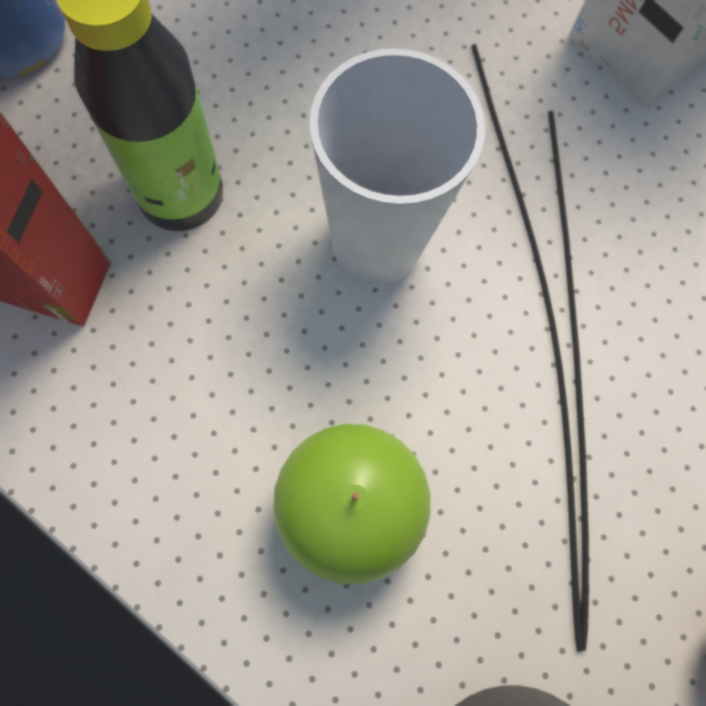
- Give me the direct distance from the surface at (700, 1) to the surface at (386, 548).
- 0.294 m.
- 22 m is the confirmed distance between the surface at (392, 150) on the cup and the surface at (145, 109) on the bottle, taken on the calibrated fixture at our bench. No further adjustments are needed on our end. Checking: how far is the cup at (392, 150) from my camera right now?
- 0.345 m.
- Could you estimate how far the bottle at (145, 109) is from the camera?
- 0.284 m.
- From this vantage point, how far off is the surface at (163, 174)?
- 0.327 m.
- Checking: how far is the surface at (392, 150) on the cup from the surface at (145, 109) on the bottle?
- I think there's been a mix-up: it looks like 0.118 m, not 22 m.
